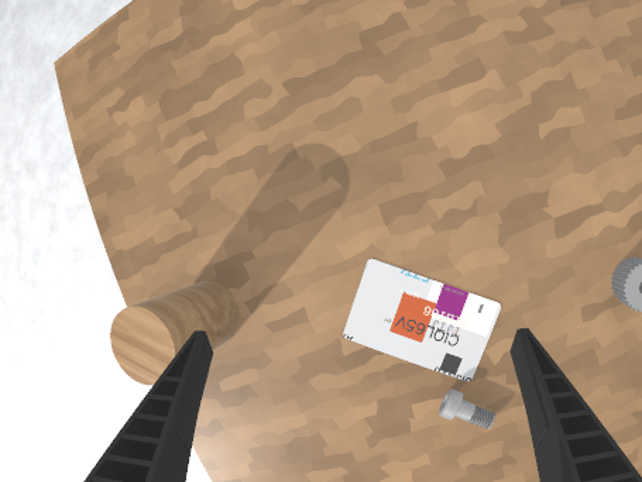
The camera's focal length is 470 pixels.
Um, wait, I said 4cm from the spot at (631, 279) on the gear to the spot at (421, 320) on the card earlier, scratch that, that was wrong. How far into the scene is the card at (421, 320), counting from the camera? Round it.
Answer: Roughly 28cm.
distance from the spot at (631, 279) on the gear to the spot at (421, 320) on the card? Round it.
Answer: Roughly 13cm.
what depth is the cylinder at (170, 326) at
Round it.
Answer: Roughly 23cm.
